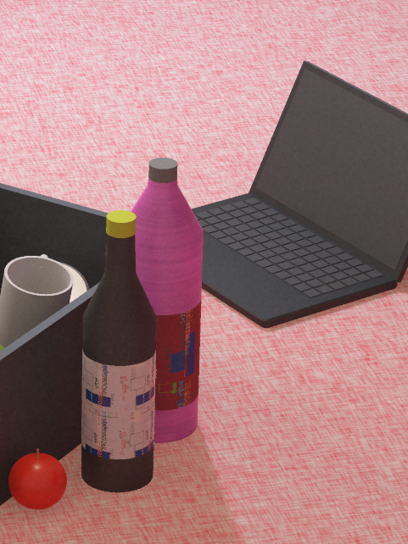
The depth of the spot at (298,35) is 4.1 m.
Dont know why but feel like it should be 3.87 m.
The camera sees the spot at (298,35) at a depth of 4.1 m.
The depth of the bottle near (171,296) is 2.94 m.
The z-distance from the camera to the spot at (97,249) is 3.15 m.
